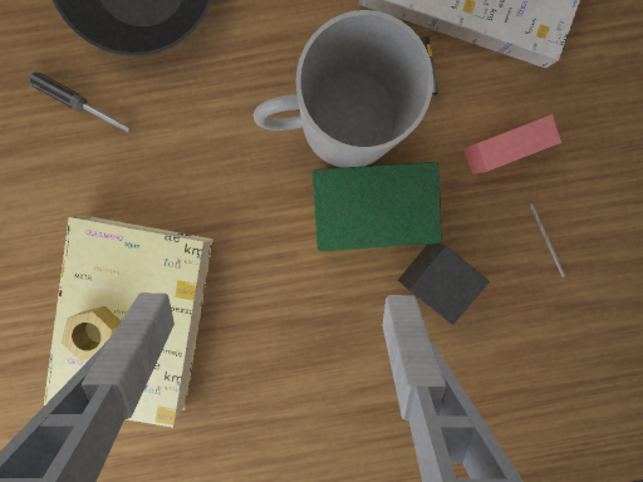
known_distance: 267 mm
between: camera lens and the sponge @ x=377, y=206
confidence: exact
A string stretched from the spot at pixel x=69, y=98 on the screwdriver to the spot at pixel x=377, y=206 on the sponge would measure 223 mm.
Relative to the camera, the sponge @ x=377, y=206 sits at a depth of 267 mm.
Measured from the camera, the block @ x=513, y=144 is 263 mm away.
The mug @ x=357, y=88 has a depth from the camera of 280 mm.
